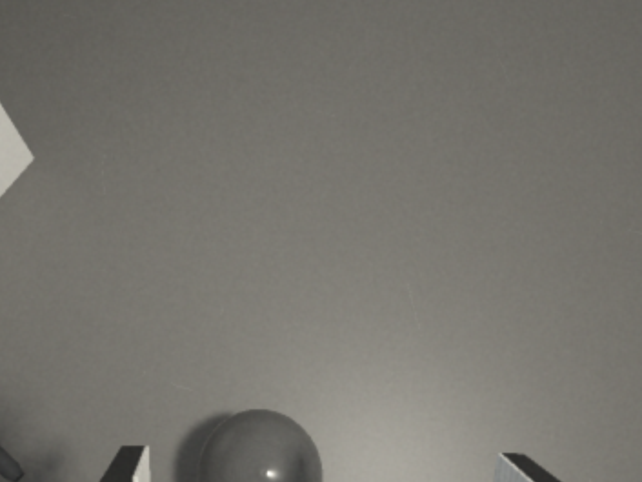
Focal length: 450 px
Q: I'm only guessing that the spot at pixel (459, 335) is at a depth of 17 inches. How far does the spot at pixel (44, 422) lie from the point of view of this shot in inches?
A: 9.4 inches.
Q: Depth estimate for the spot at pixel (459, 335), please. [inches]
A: 12.6 inches.
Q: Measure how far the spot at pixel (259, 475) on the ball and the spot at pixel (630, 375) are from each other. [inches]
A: 10.5 inches.
